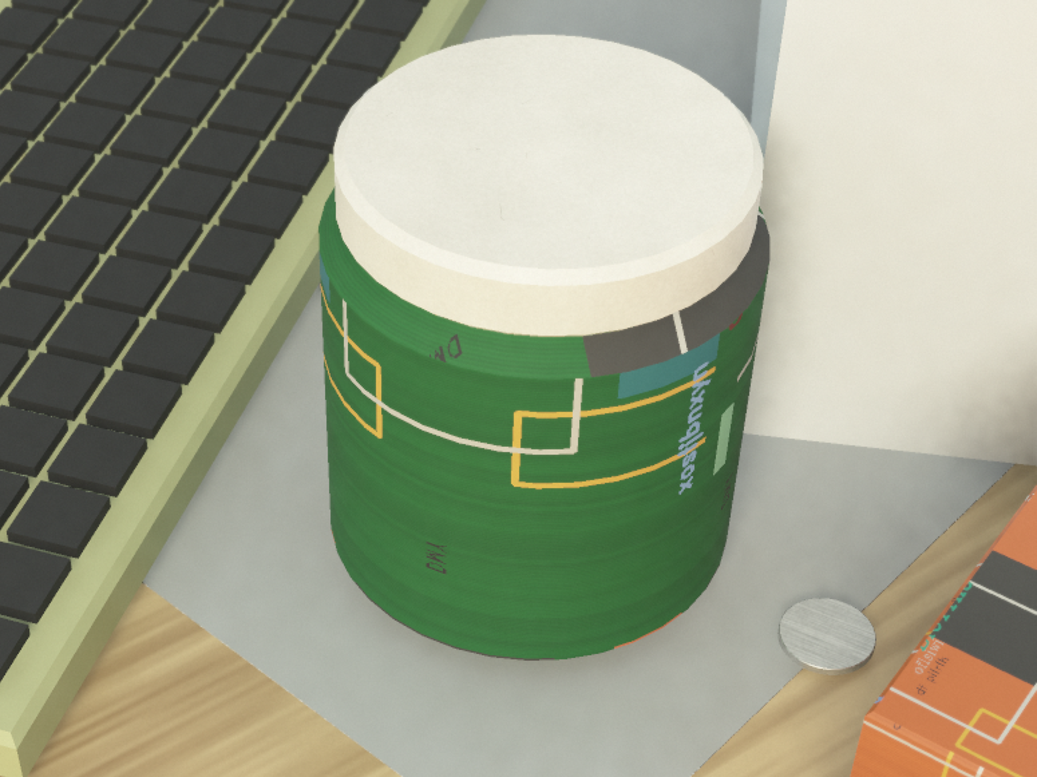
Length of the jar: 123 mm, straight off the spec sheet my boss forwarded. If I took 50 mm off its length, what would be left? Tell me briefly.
That would be 73 mm.
